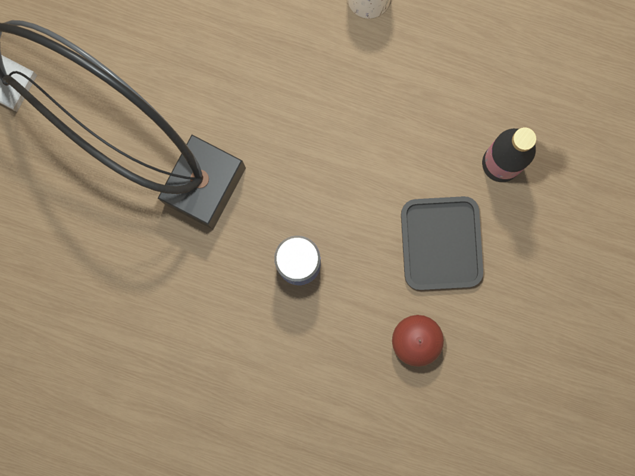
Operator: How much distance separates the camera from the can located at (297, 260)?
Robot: 1.8 m
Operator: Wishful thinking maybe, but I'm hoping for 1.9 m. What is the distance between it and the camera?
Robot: 1.8 m
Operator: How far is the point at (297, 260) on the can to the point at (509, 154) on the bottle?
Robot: 0.3 m
